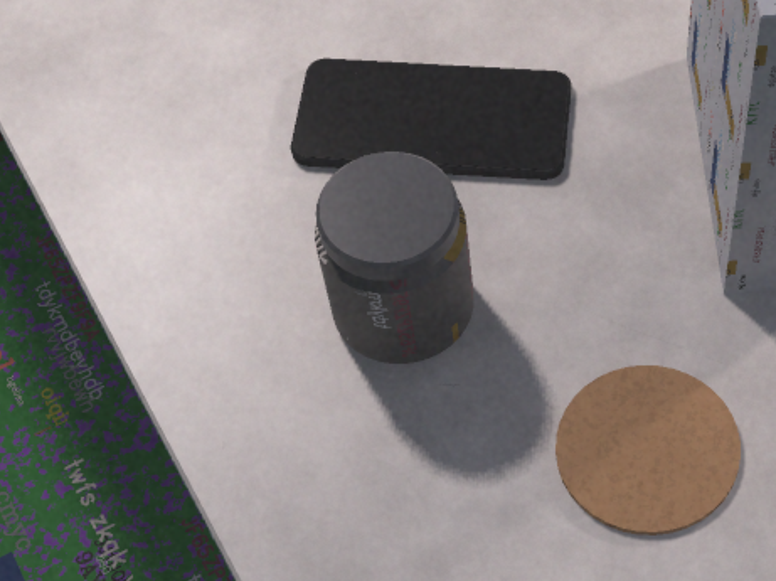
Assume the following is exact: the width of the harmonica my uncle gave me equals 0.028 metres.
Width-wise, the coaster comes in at 0.093 metres.
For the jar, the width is 0.071 metres.
